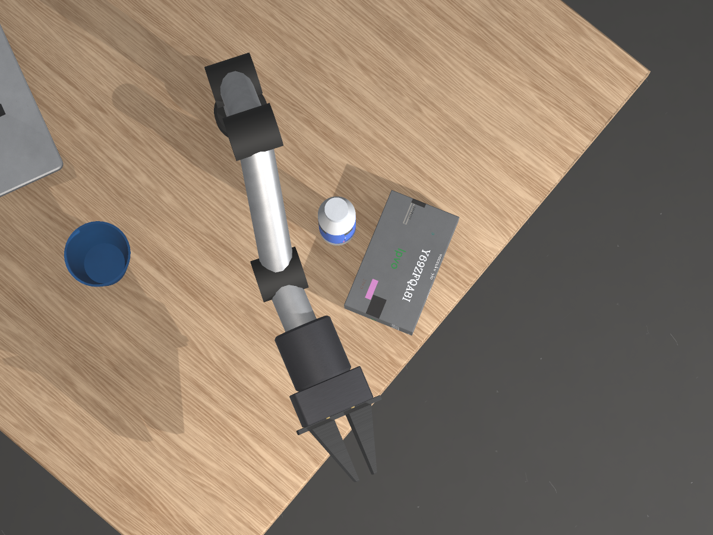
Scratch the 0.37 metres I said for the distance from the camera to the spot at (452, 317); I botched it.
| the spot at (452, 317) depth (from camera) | 3.36 metres |
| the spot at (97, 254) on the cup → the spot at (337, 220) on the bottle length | 0.34 metres |
